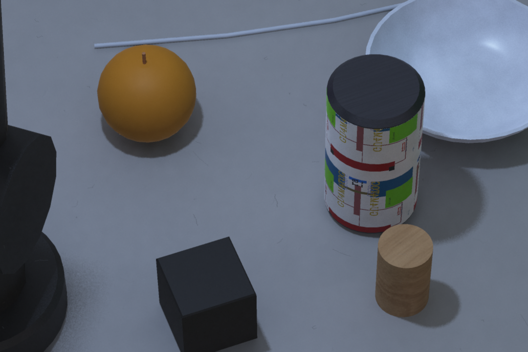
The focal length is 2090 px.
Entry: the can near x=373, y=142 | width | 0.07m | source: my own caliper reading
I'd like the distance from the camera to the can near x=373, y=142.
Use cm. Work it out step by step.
Real size ≈ 7.0 cm (as stated)
Opposite edges: (325, 142), (421, 144)
Size in the image = √((421 − 325)² + (144 − 142)²) = 96 px
Distance from the camera = focal length × real size ÷ size in the image = 2090 × 7.0 ÷ 96 = 152.4 cm
